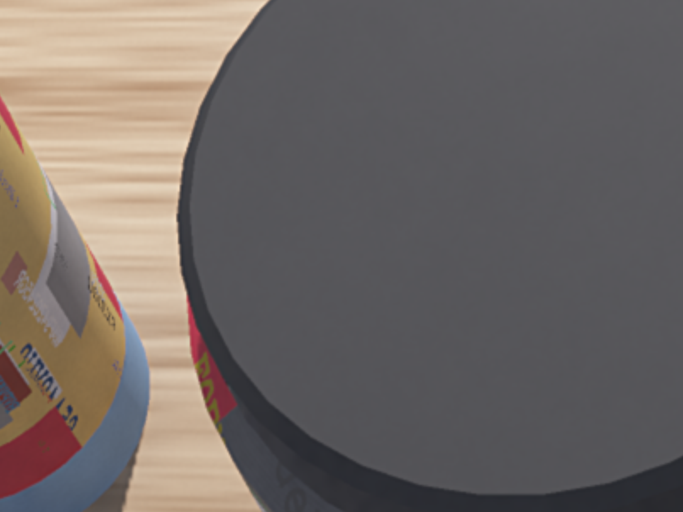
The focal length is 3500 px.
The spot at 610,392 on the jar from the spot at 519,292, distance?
Estimated: 16 mm.
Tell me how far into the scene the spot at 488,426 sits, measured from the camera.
It's about 361 mm away.
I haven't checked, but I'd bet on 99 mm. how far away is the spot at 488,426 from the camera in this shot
I'd estimate 361 mm.
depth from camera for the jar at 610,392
Its depth is about 360 mm.
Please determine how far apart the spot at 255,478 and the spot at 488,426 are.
They're about 36 mm apart.
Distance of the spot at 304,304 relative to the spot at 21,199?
They're about 118 mm apart.
